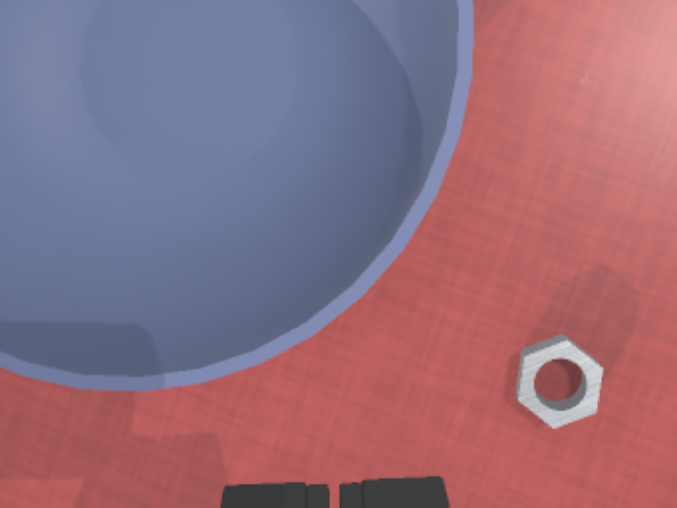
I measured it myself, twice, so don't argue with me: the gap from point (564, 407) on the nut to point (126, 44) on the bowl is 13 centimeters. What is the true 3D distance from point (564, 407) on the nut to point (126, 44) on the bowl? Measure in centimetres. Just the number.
13
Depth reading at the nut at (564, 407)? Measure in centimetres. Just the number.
22.1
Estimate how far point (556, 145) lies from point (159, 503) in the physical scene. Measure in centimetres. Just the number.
12.6
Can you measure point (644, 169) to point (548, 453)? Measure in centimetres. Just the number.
6.9
